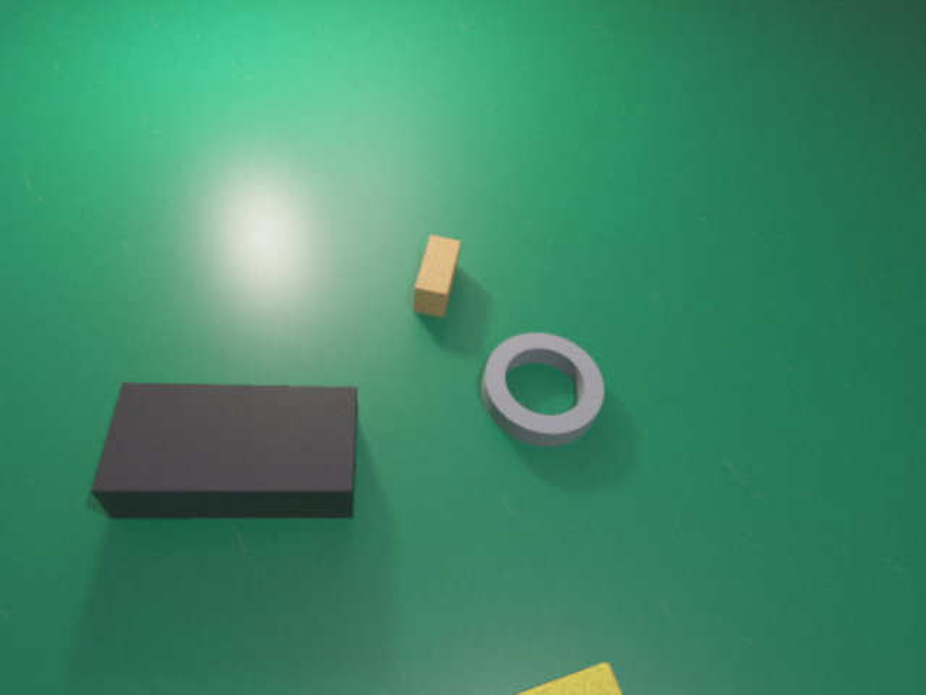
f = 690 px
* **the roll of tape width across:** 111 mm
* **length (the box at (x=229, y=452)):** 190 mm
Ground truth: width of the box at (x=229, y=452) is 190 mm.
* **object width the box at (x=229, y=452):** 190 mm
